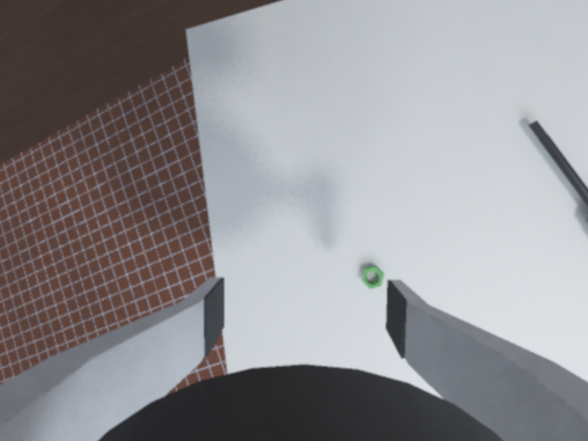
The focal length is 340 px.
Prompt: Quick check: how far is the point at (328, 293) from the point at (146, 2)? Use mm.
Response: 1457

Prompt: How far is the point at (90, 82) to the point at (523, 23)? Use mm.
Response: 1532

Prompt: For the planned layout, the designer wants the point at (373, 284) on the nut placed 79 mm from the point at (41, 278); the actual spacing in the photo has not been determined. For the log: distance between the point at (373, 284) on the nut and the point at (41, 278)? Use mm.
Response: 281

